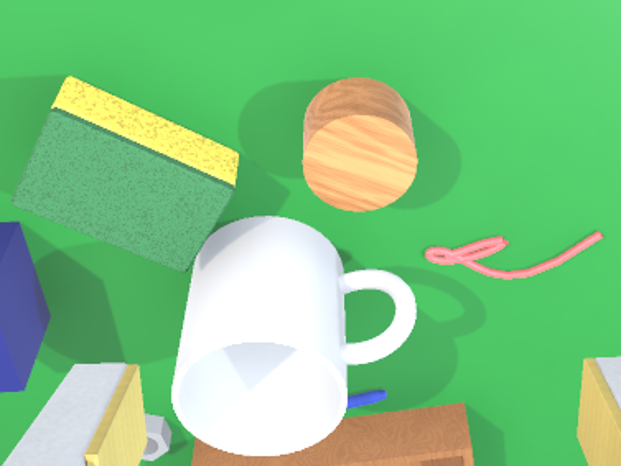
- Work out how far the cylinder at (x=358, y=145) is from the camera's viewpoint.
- The camera sees the cylinder at (x=358, y=145) at a depth of 38.7 cm.
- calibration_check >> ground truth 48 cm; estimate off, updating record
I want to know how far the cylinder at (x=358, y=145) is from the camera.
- The camera is separated from the cylinder at (x=358, y=145) by 48 cm.
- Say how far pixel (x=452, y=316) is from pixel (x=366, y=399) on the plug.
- In the real scene, pixel (x=366, y=399) on the plug and pixel (x=452, y=316) are separated by 9.4 cm, point to point.
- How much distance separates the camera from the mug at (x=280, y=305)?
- The range from the camera to the mug at (x=280, y=305) is 49.7 cm.
